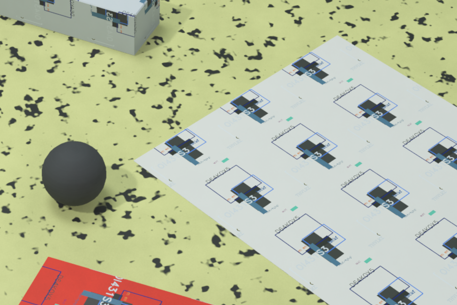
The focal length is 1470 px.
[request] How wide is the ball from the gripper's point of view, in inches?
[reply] 1.6 in, roughly.
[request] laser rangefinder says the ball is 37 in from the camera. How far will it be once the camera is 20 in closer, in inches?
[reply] It works out to 17 in.
